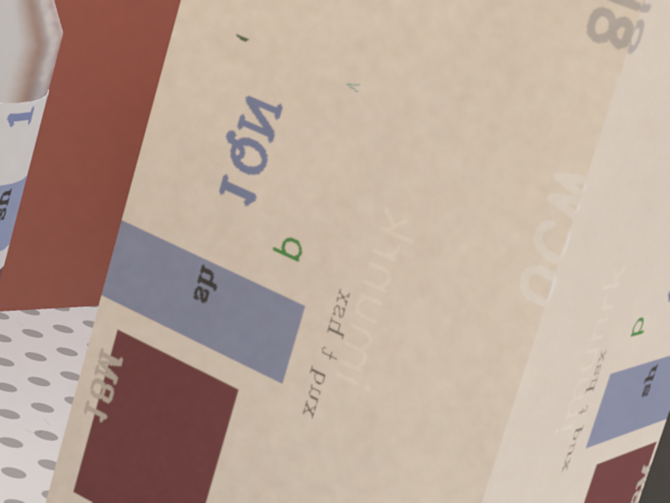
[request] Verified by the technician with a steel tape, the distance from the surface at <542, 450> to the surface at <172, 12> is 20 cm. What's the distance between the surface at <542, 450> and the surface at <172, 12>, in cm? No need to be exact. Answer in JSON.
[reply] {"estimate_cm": 20}
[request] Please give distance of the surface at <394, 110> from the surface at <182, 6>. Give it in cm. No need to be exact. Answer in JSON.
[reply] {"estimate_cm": 3}
